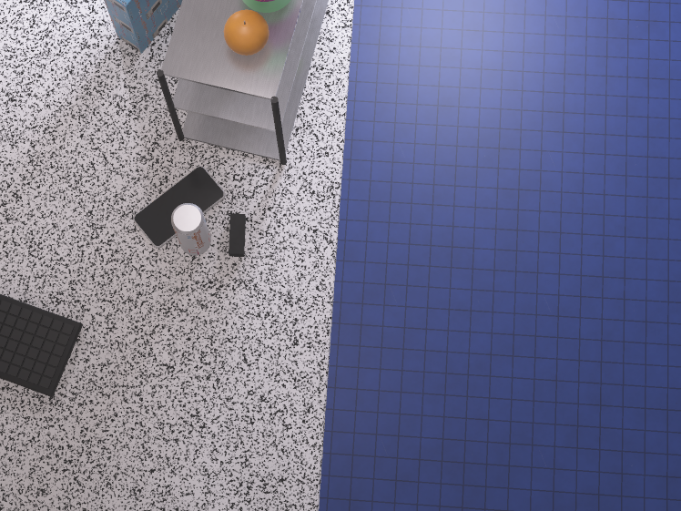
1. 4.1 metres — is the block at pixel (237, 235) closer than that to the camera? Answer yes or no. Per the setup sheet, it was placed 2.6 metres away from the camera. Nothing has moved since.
Yes.
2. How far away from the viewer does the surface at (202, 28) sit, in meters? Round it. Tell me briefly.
The surface at (202, 28) is at a depth of 2.4 metres.
